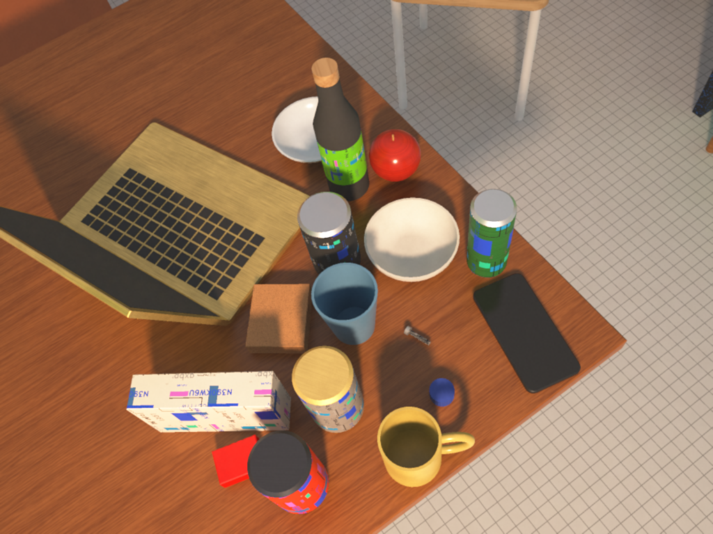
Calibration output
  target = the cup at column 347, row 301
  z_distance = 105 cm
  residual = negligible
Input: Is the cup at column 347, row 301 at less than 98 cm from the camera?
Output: No
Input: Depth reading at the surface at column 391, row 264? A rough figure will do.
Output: The depth is 109 cm.
